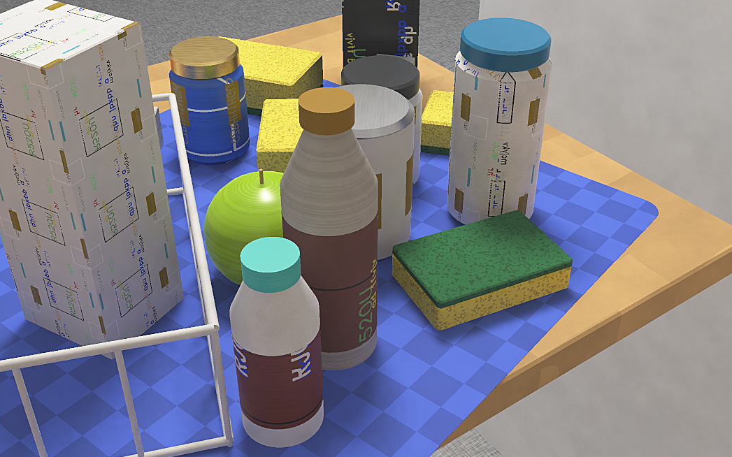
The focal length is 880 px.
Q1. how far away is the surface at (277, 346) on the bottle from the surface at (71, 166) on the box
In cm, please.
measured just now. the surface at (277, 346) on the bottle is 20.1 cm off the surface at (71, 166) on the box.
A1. It's 20.1 cm, as stated.

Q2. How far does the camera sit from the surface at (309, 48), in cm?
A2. That's 127.7 cm.

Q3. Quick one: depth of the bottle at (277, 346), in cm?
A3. Depth: 61.4 cm.

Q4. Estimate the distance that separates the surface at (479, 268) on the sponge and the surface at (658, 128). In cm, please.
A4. 66.7 cm

